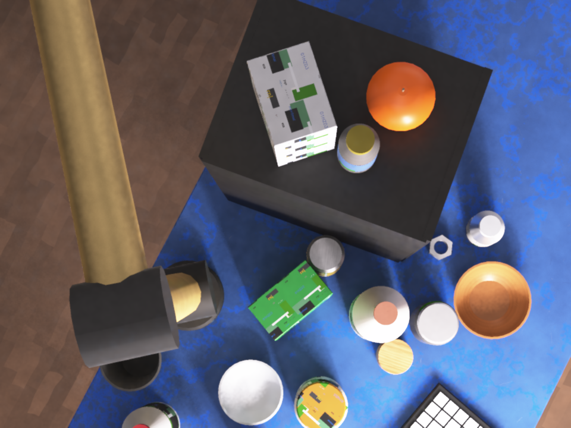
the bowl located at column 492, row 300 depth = 1.9 meters
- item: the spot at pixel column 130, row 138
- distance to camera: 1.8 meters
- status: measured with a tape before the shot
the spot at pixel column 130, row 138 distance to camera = 1.8 meters
